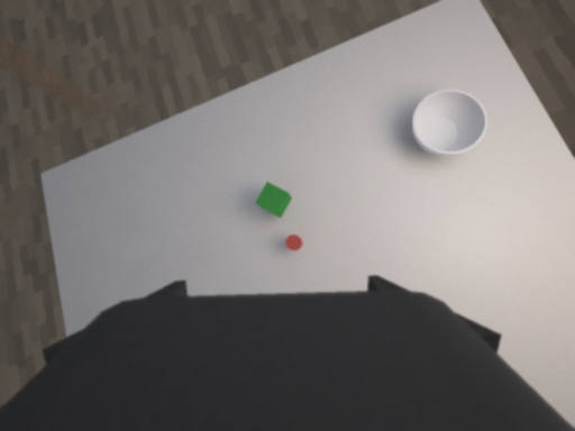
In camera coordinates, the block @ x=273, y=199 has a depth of 42.2 cm.
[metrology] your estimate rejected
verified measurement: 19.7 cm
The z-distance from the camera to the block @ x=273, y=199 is 19.7 cm.
